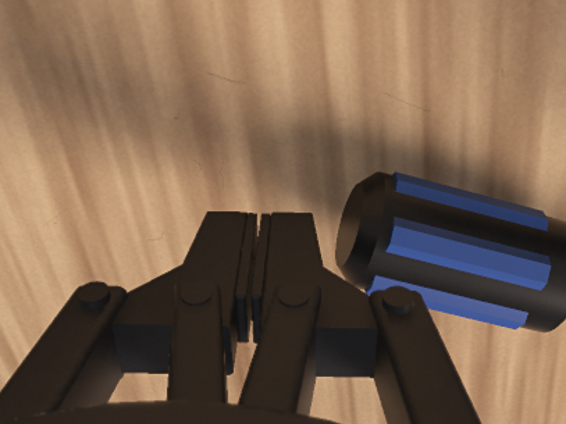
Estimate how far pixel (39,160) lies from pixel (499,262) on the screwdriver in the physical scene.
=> ~9 cm
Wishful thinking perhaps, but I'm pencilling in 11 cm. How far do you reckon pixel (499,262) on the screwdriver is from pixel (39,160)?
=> ~9 cm
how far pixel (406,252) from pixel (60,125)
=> ~7 cm
